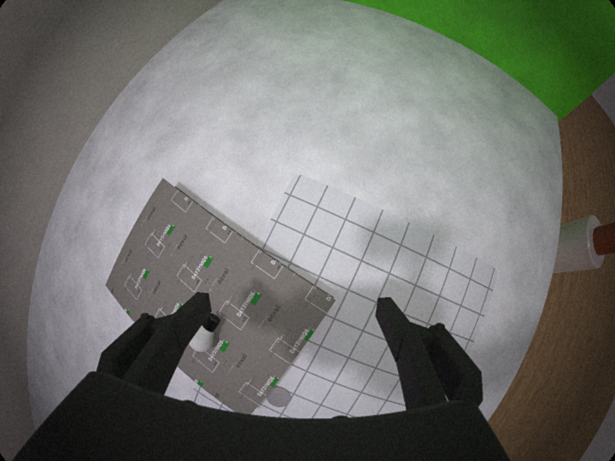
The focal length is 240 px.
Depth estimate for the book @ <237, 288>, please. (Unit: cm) I'd estimate 19 centimeters.
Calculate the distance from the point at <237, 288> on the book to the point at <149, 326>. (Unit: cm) They're about 11 centimeters apart.
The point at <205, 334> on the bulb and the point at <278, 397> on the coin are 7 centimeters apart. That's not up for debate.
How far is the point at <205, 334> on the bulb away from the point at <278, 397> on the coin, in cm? 7 centimeters, as you mentioned.
